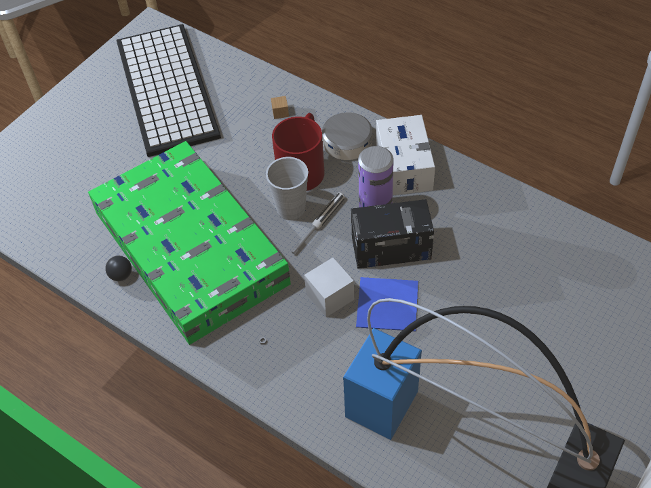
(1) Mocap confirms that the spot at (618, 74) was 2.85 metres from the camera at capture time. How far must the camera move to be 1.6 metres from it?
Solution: 1.25 metres
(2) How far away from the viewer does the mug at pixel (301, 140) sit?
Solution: 1.58 metres
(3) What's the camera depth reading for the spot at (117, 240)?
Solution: 1.5 metres
